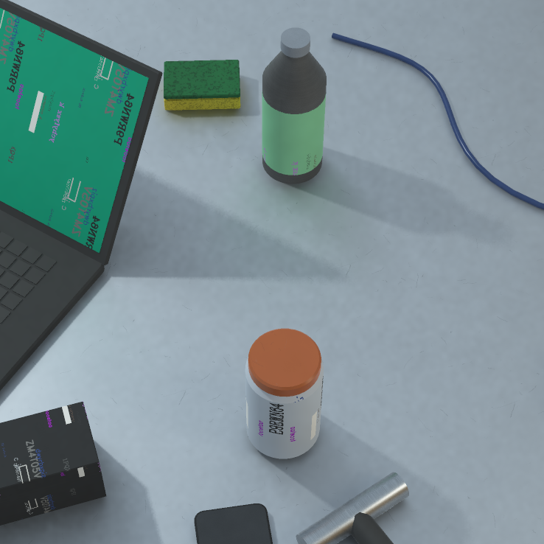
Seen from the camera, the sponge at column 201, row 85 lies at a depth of 1.5 m.
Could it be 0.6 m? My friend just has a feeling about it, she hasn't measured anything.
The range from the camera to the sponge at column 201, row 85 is 1.5 m.
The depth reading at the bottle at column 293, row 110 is 1.4 m.
